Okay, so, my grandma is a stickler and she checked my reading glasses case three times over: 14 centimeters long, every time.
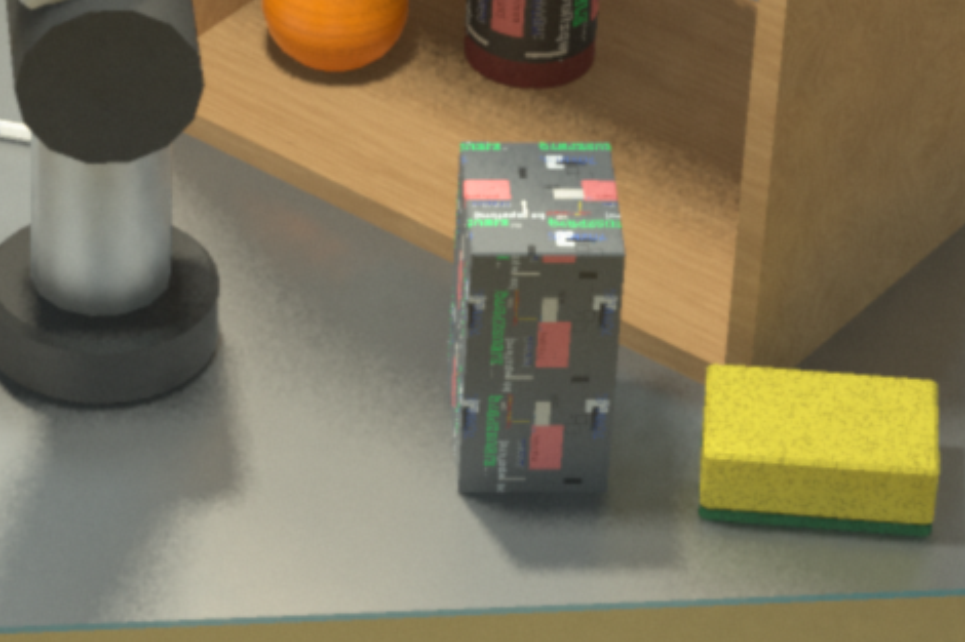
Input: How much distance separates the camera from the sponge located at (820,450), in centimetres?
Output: 217
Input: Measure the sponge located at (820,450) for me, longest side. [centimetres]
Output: 10
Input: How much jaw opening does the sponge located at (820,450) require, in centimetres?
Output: 7
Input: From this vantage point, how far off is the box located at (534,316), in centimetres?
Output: 215
